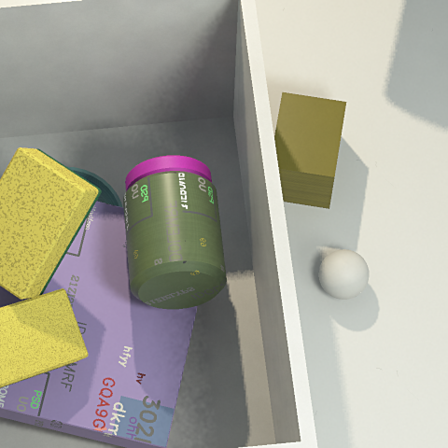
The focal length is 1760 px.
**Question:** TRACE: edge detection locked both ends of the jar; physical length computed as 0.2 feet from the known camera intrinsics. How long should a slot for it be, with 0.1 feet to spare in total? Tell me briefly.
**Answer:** Going by the figure you gave, it's 0.3 feet.

